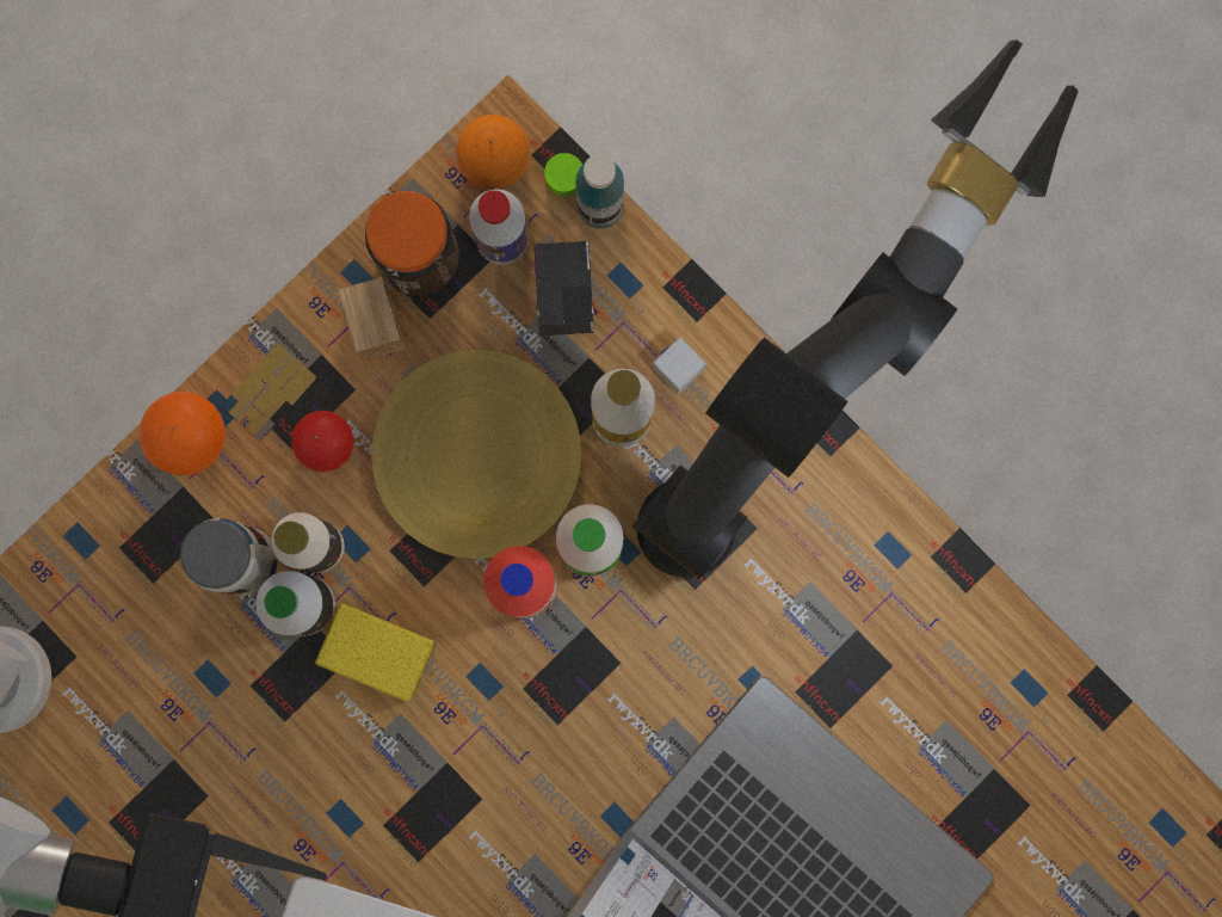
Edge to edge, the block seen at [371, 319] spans 5 centimeters.
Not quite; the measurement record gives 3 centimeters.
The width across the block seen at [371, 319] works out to 3 centimeters.
